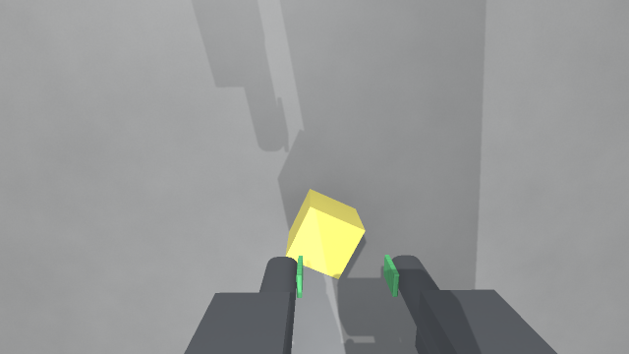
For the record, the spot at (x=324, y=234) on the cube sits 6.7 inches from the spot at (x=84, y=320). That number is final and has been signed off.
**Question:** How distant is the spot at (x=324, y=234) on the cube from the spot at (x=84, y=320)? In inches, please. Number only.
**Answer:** 6.7

